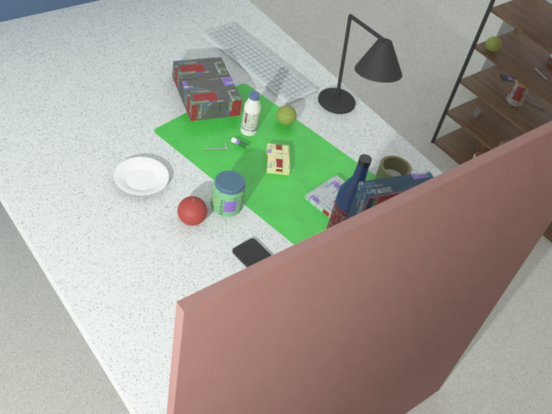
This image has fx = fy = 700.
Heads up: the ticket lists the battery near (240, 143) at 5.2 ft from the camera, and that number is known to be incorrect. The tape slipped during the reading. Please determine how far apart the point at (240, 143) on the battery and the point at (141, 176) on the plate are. ~1 ft
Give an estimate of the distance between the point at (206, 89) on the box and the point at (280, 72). ~1 ft
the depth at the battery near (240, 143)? ~6.6 ft
